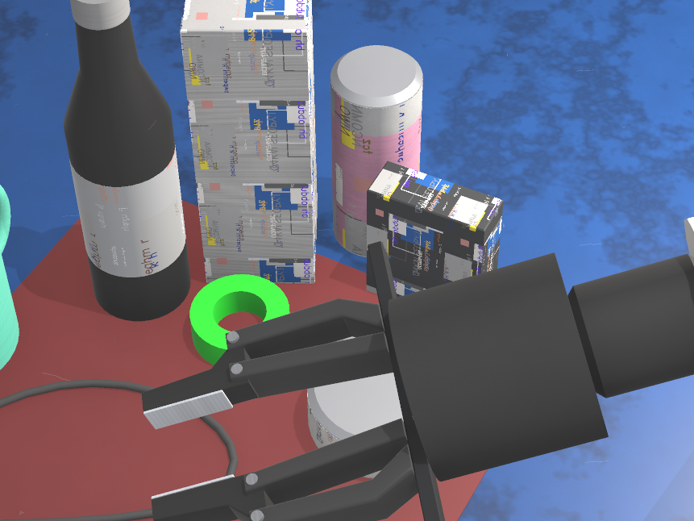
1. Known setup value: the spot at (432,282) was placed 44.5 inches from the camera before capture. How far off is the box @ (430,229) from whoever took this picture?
about 43 inches
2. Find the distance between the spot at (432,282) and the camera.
44.5 inches
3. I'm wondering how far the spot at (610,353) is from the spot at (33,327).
about 23 inches
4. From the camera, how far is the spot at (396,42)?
about 53.6 inches
